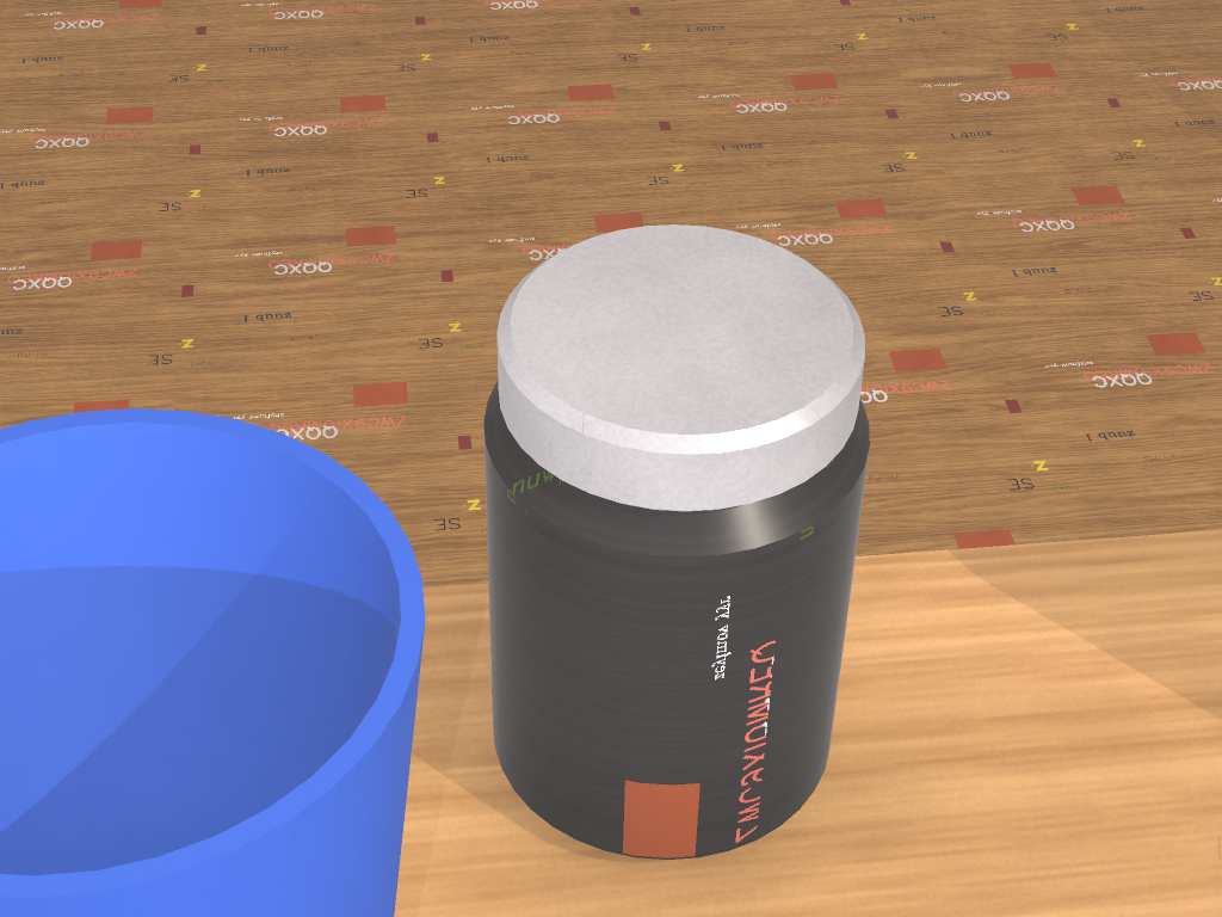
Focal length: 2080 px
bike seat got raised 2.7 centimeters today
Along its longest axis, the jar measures 10.7 centimeters.
